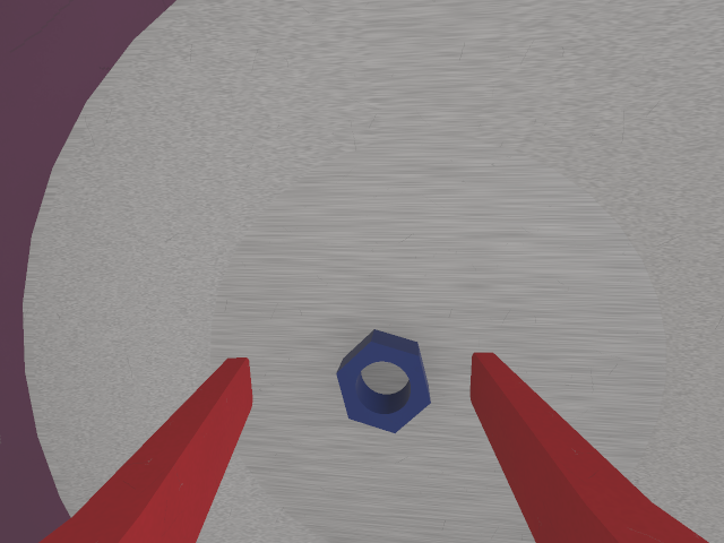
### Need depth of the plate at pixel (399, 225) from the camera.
12.2cm.

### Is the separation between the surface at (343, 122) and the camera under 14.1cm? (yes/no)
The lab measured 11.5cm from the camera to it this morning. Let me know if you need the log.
Yes.

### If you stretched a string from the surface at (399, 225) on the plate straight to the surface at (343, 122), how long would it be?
3.5cm.

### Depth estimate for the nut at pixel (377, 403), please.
12cm.

